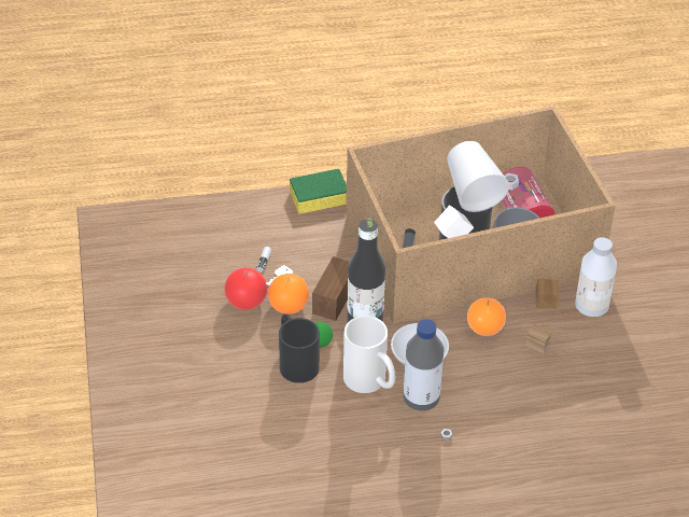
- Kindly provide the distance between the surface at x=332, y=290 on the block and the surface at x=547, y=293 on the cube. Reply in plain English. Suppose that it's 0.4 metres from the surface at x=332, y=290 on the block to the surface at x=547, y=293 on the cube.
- That's given as 0.4 metres.
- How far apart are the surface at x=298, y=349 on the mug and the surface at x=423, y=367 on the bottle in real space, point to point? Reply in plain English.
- Straight line: 0.23 metres.
